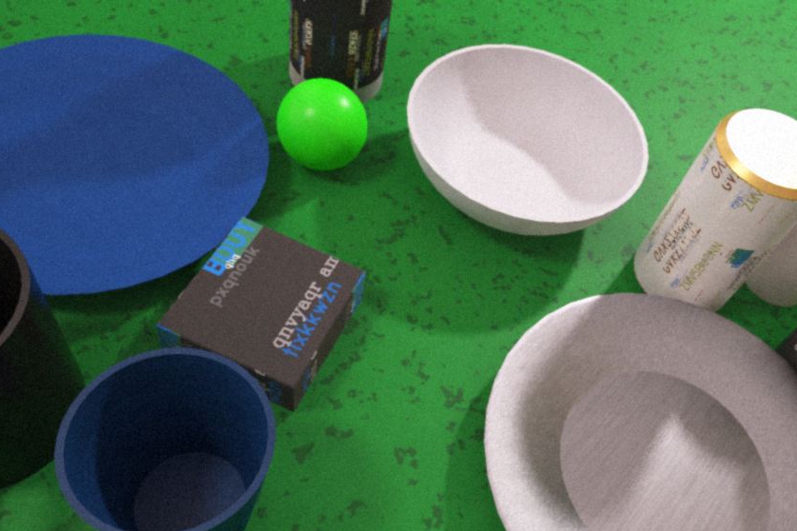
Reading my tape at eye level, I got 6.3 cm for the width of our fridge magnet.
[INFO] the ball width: 5.5 cm.
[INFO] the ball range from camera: 44 cm.
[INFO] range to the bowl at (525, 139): 52.9 cm.
